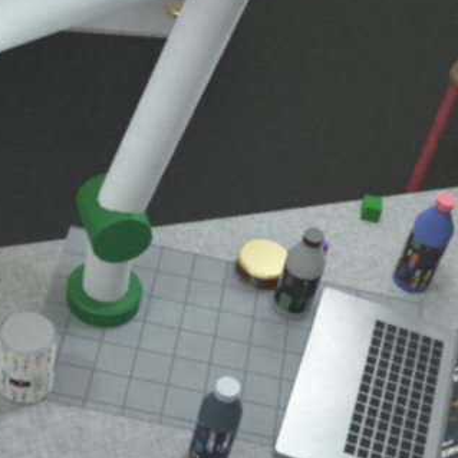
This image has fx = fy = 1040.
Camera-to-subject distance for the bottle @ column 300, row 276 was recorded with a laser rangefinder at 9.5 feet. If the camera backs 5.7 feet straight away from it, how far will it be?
15.2 feet
